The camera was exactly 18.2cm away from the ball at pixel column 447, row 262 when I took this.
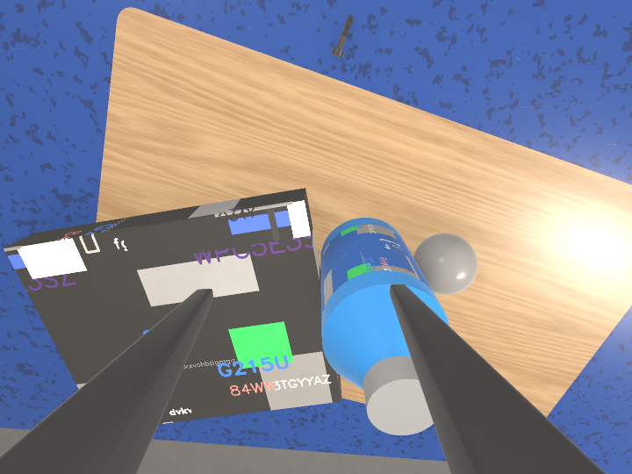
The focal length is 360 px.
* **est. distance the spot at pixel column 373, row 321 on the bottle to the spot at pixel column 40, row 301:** 18.7cm.
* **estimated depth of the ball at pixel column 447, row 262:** 18.2cm.
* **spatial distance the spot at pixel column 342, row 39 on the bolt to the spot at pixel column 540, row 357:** 23.4cm.
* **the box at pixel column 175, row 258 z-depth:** 19cm.
